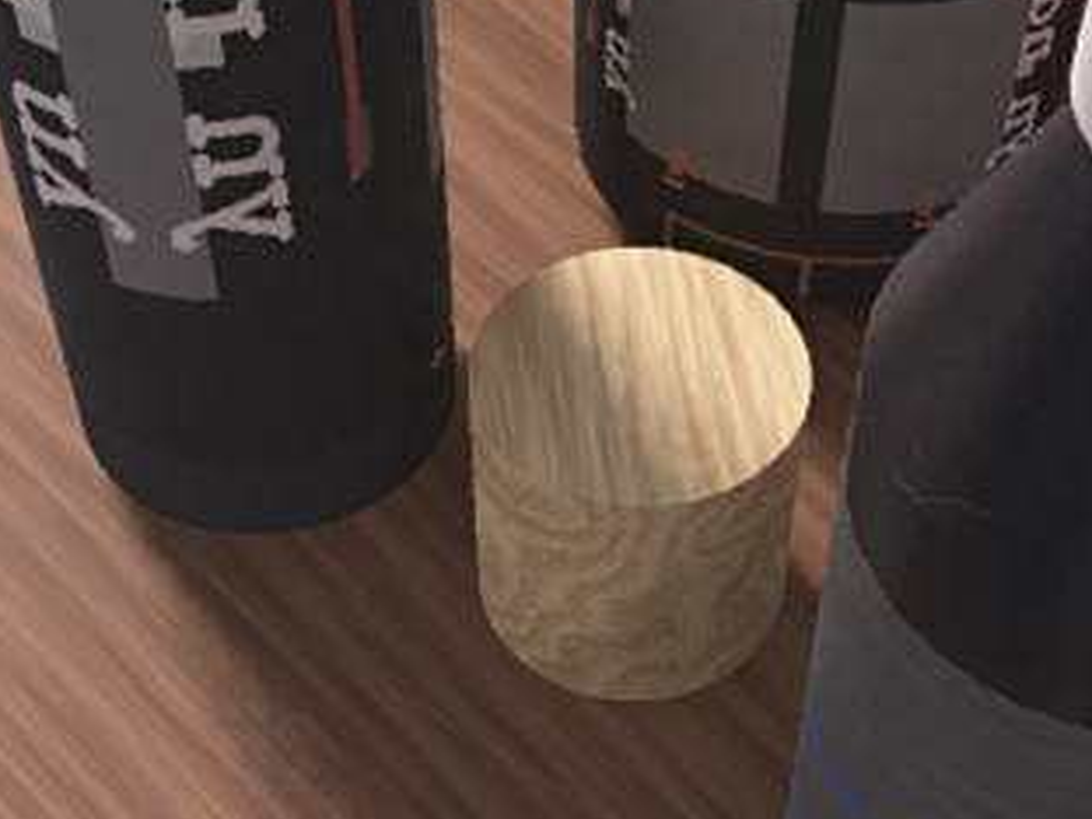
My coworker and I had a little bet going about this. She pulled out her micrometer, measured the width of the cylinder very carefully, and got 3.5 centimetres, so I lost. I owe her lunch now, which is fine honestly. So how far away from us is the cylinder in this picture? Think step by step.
Real span ≈ 3.5 cm (as stated)
Edges: (474, 474), (796, 474)
Span in pixels = 796 − 474 = 322 px
Focal length ≈ 2230 px
Distance = focal length × real span ÷ span in pixels = 2230 × 3.5 ÷ 322 = 24.2 cm
